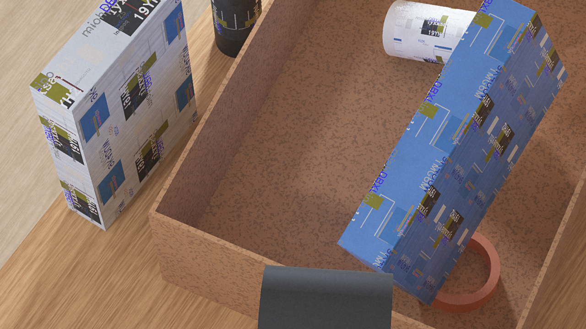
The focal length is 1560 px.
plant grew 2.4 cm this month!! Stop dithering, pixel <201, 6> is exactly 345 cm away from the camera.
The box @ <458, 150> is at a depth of 183 cm.
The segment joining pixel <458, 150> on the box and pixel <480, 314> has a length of 31 cm.
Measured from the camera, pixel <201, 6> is 345 cm away.
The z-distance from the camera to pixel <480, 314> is 205 cm.
